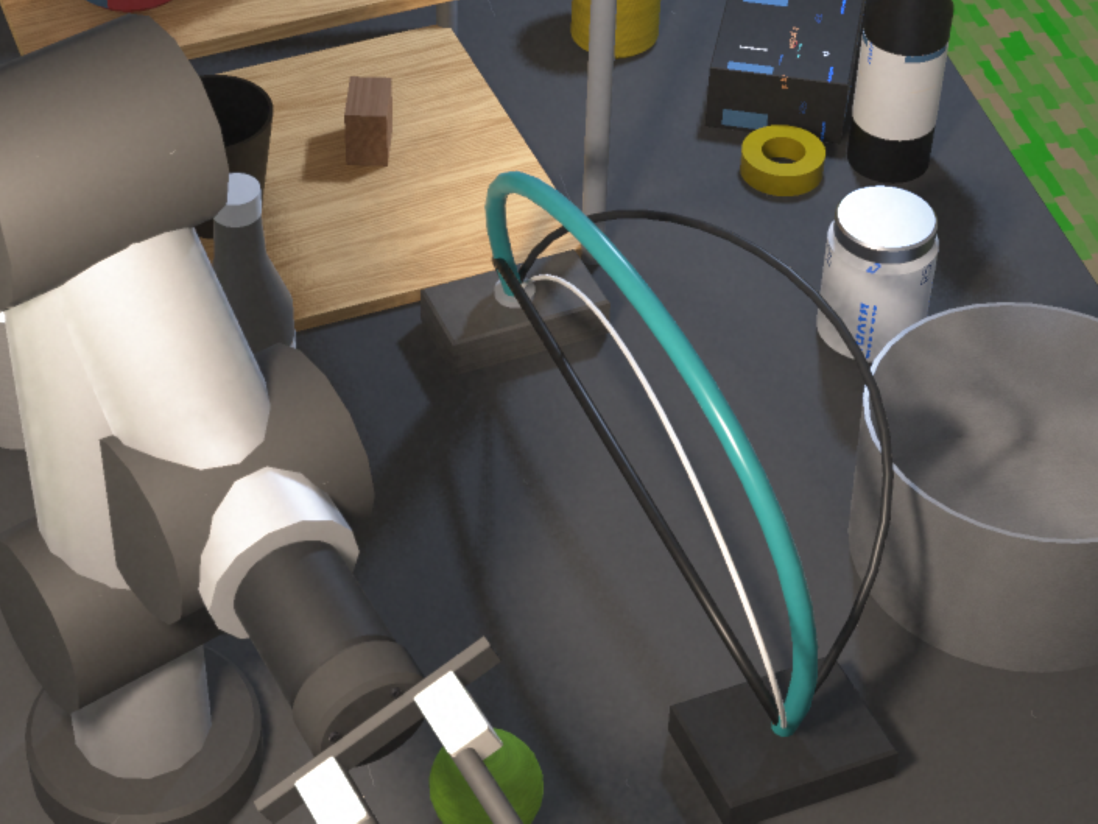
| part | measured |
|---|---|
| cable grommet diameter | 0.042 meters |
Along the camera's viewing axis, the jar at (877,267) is 1.54 meters out.
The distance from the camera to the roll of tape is 1.72 meters.
